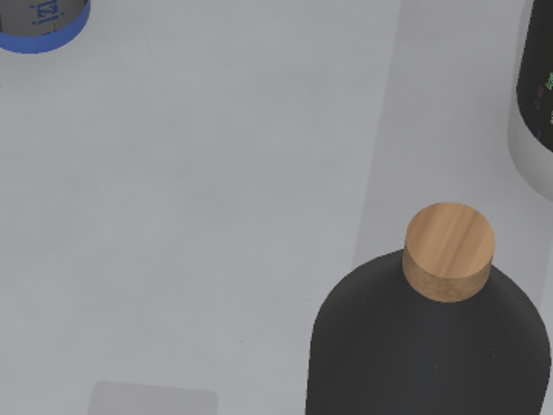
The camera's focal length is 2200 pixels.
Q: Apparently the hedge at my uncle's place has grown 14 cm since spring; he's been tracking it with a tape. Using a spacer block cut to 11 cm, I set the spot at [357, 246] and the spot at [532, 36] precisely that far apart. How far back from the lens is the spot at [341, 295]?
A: roughly 63.1 cm
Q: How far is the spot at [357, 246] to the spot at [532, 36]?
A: 11 cm
